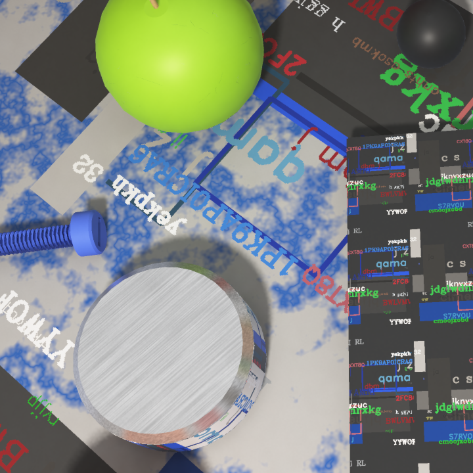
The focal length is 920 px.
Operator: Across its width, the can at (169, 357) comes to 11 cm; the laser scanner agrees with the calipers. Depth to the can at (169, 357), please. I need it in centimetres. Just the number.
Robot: 54.5
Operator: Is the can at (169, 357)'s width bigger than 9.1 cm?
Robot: Yes
